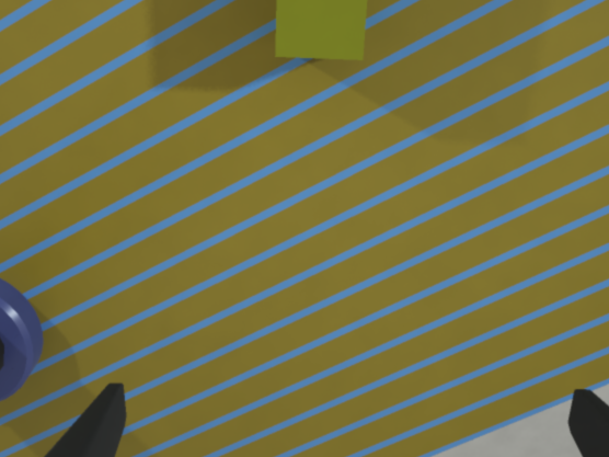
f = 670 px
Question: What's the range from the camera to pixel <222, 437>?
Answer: About 45.7 centimetres

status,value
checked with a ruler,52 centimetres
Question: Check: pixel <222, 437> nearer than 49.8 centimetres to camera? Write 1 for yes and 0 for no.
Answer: 0

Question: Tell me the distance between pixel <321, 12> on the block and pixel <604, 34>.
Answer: About 18.3 centimetres

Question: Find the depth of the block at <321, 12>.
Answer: About 35.2 centimetres

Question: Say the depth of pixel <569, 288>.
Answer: About 47.4 centimetres

